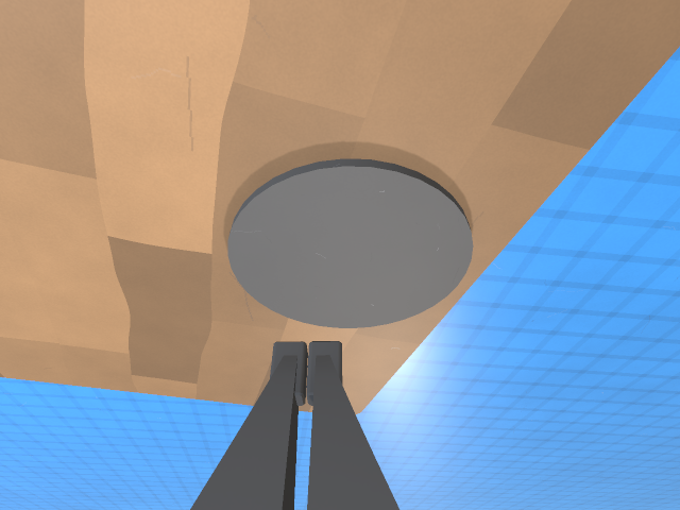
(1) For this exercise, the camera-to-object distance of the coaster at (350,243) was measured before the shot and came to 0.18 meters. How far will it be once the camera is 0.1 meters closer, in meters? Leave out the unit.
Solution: 0.08
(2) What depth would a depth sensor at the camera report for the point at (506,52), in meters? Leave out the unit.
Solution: 0.125
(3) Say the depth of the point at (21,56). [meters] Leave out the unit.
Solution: 0.126
